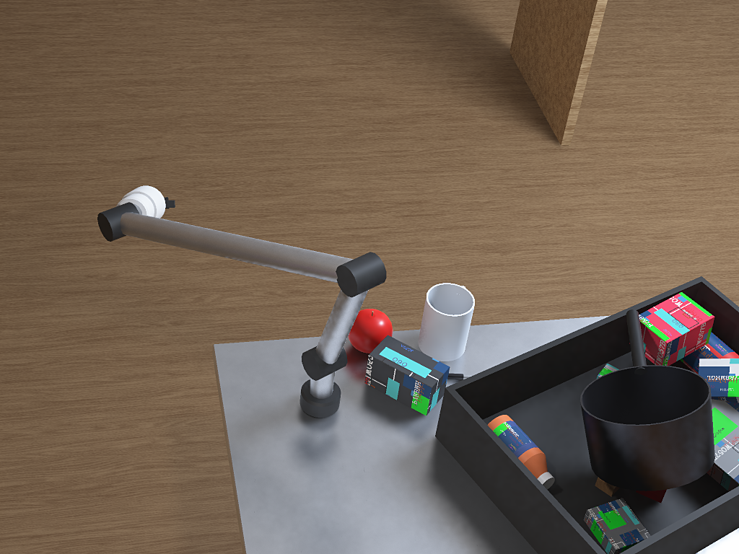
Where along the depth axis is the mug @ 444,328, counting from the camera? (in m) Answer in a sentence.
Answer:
The mug @ 444,328 is at a depth of 2.11 m.
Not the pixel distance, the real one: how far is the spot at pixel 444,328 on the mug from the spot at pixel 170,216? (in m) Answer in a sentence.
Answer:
From the spot at pixel 444,328 on the mug to the spot at pixel 170,216 it is 1.5 m.
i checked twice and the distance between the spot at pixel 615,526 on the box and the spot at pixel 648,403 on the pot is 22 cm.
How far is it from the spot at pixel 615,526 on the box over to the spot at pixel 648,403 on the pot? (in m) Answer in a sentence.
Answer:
As the crow flies, the spot at pixel 615,526 on the box to the spot at pixel 648,403 on the pot is 0.22 m.
